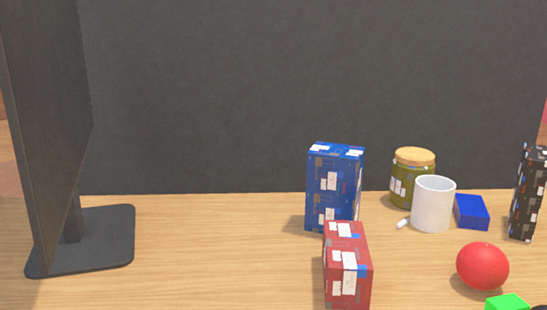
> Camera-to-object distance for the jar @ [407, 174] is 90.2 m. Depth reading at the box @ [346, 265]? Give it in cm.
It's roughly 63.2 cm from the lens.
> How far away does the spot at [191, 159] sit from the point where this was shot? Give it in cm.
123.8 cm, roughly.
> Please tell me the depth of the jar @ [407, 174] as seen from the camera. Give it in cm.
That 90.2 m doesn't fit this picture. I'd estimate 90.2 cm.
